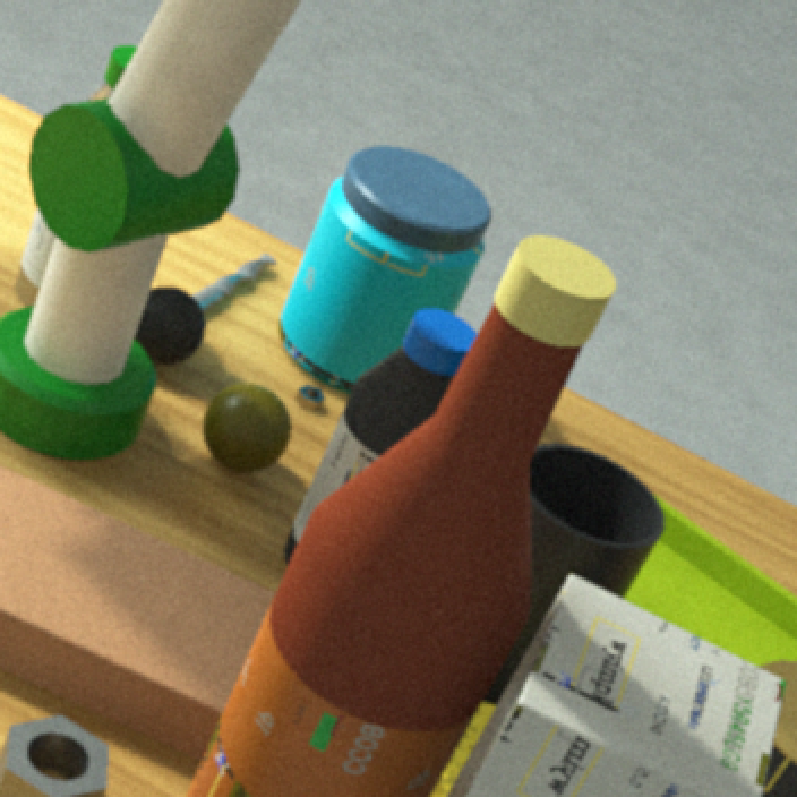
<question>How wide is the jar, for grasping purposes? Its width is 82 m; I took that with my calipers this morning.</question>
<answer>82 m can't be right. It looks like about 82 mm.</answer>
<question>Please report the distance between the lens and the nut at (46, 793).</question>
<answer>724 mm, roughly.</answer>
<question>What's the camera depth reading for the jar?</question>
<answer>985 mm, roughly.</answer>
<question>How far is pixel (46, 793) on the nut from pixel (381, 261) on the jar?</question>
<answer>Around 373 mm, point to point.</answer>
